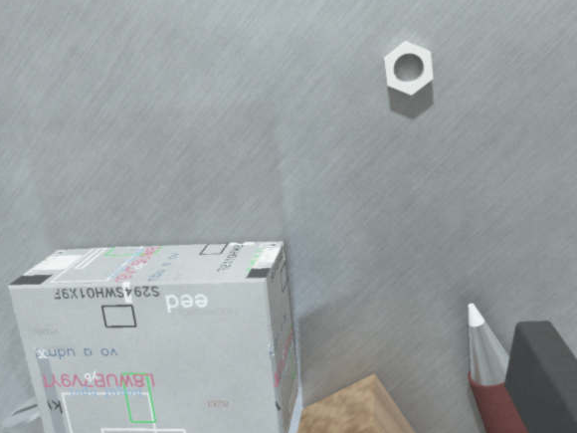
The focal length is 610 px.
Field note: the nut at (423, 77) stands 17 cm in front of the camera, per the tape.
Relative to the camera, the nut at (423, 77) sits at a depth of 17 cm.
